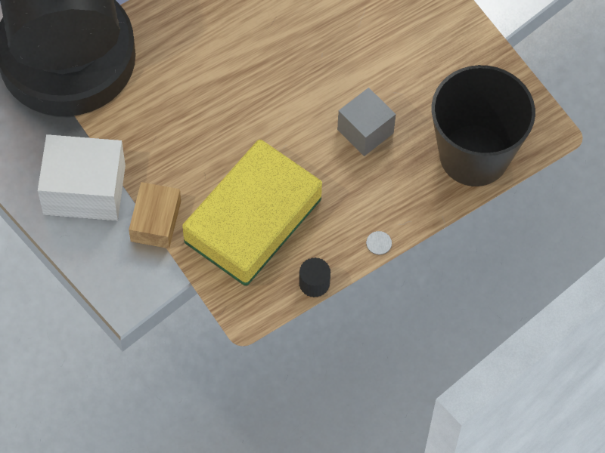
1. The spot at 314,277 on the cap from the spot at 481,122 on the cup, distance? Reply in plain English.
Around 22 centimetres.
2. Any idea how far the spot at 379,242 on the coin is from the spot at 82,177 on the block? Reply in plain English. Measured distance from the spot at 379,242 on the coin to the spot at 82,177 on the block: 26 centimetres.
The stated value is 26 centimetres.
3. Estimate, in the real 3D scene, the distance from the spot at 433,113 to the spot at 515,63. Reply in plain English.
15 centimetres
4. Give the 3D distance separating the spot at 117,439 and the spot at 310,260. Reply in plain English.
Straight line: 69 centimetres.
